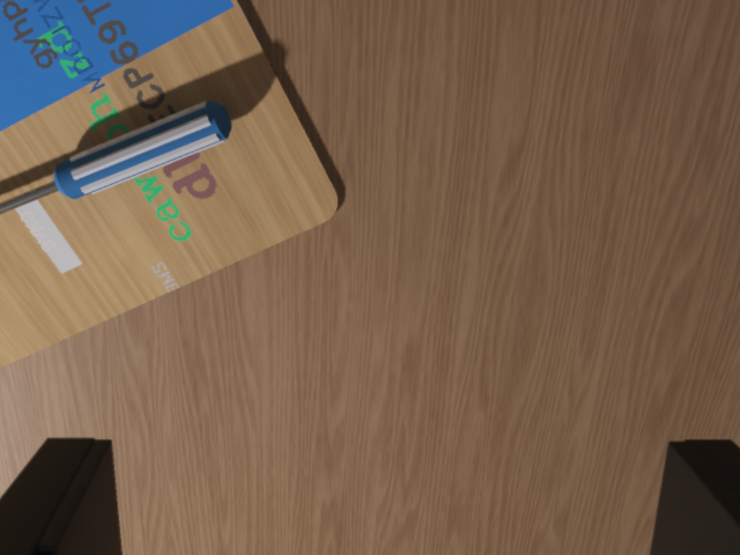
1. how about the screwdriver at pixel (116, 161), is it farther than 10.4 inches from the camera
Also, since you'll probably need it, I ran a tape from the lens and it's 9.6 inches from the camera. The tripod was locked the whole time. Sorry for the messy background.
nope
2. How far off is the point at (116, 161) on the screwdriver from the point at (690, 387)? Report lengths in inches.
It comes to 9.3 inches.
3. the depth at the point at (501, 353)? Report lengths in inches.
Depth: 11.8 inches.
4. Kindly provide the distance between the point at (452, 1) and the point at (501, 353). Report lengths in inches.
It comes to 5.2 inches.
